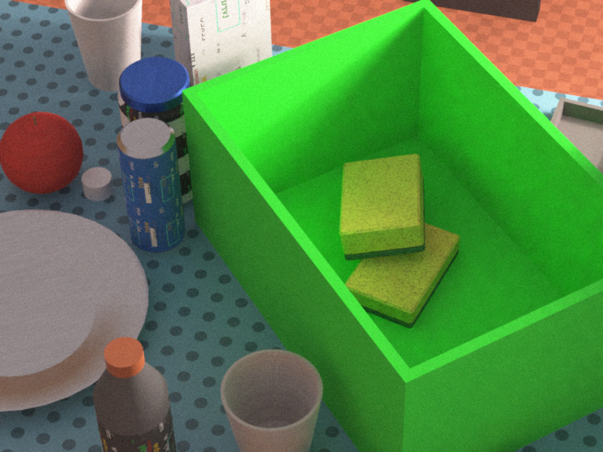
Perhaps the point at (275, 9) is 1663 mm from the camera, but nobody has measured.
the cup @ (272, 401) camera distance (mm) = 1318
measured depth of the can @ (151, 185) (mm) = 1403
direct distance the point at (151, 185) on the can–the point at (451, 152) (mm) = 310
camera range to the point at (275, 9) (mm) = 3042
